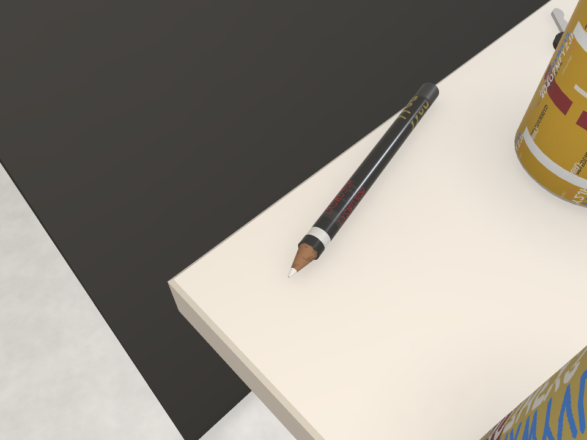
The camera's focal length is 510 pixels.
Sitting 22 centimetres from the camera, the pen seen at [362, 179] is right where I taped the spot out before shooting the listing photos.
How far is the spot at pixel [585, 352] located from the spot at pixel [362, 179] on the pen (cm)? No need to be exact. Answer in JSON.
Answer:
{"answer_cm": 13}
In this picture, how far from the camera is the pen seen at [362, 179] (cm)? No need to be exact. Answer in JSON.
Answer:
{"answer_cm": 22}
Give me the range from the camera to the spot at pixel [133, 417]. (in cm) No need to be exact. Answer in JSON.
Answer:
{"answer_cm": 105}
